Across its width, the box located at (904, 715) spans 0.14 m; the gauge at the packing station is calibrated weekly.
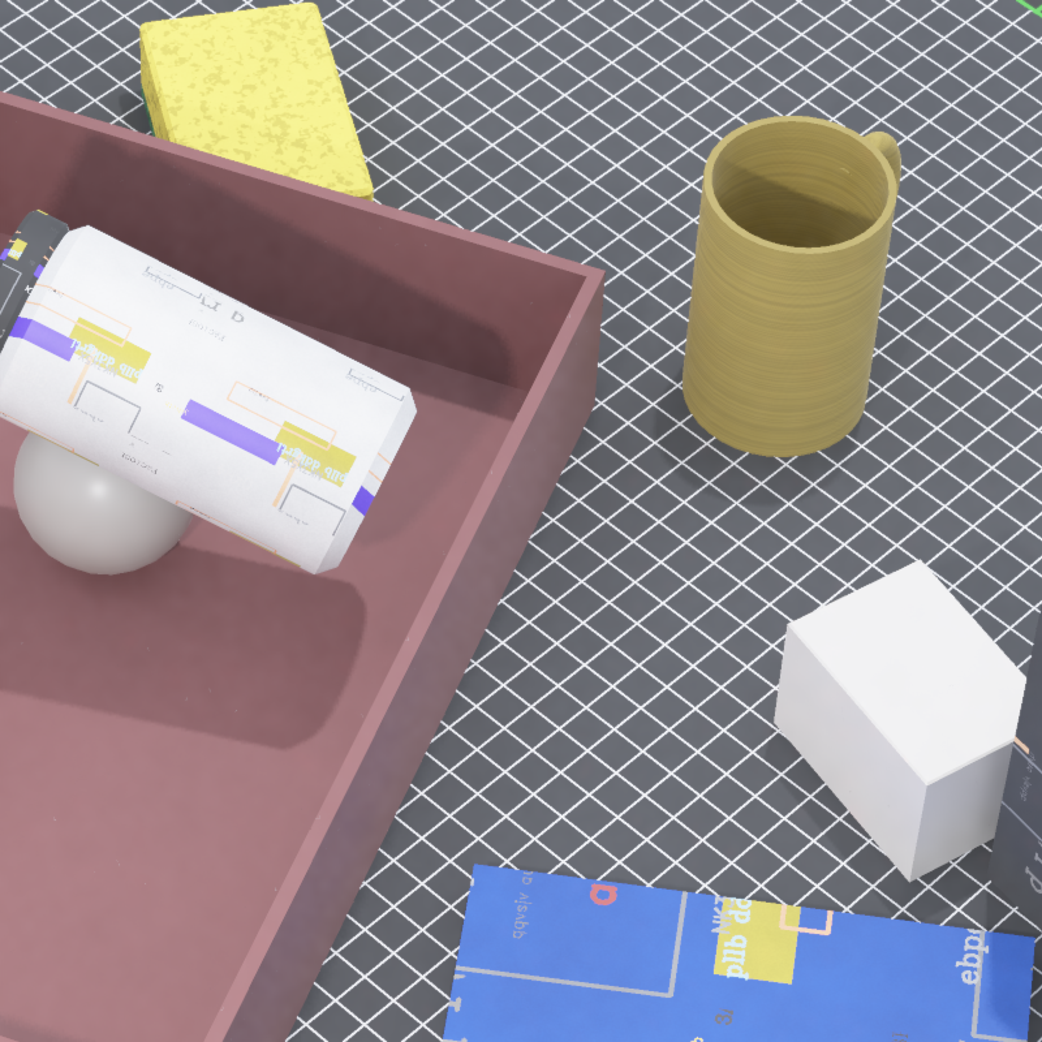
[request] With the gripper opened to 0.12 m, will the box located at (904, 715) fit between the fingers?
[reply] No.
